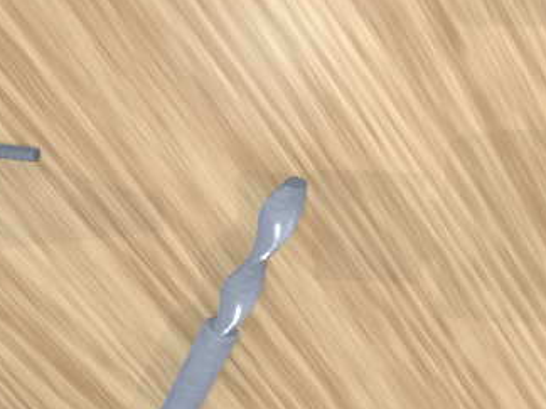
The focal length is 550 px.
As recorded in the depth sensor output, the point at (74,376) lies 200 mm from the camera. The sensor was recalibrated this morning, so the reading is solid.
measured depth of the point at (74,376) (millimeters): 200
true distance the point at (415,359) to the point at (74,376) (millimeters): 112
